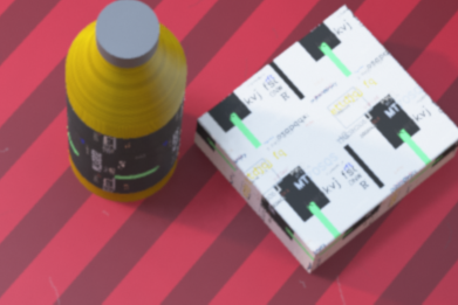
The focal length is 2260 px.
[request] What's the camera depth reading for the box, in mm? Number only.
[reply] 1189
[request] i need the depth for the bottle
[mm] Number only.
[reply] 1087
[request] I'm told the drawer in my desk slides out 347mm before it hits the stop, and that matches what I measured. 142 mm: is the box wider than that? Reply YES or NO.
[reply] NO
